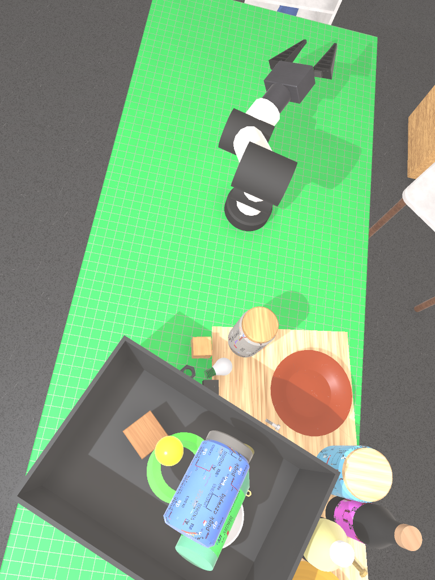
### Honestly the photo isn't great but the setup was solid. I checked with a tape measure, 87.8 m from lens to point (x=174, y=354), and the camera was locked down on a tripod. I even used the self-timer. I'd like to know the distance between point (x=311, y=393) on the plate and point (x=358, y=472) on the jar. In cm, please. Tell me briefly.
Looks like 19.1 cm.

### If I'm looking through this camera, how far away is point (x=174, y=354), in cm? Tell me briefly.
It looks closer to 87.8 cm, so I'd double-check that 87.8 m.

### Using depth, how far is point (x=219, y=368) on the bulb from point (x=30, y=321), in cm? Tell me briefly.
Estimated: 116.6 cm.

